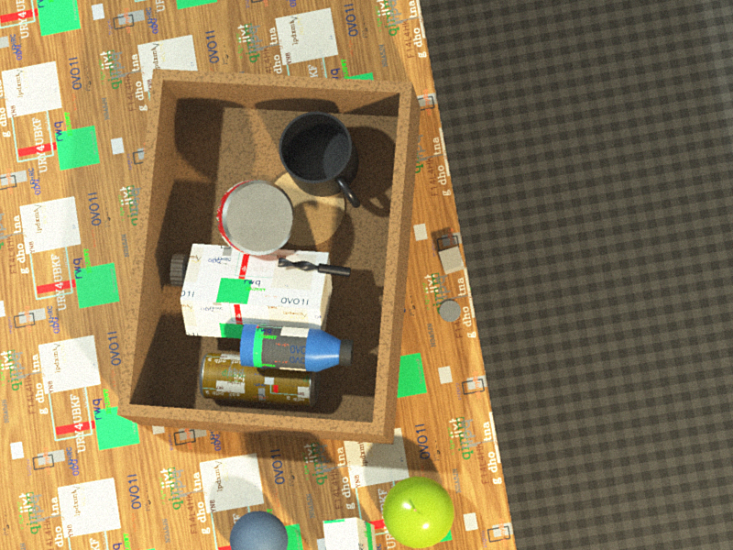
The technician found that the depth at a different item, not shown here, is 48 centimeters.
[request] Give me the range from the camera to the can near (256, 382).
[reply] Seen from the camera, the can near (256, 382) lies at a depth of 234 centimeters.
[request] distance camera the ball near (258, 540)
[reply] The camera depth at the ball near (258, 540) is 229 centimeters.
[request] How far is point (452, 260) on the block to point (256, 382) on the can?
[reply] A string stretched from point (452, 260) on the block to point (256, 382) on the can would measure 27 centimeters.
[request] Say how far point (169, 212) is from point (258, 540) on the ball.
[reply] From point (258, 540) on the ball to point (169, 212) it is 41 centimeters.
